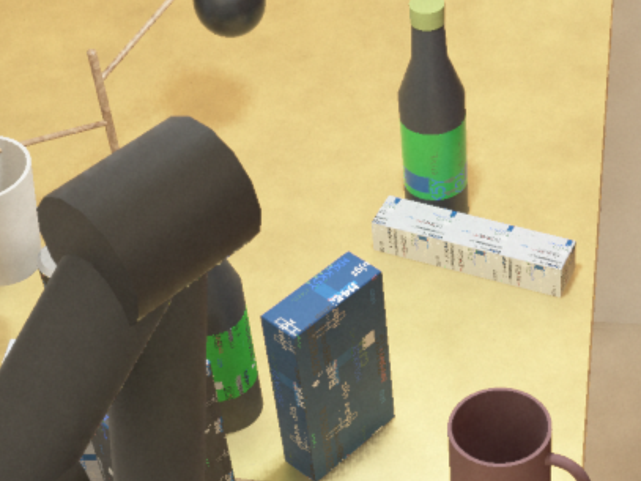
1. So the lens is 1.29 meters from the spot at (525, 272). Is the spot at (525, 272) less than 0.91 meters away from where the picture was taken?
No.
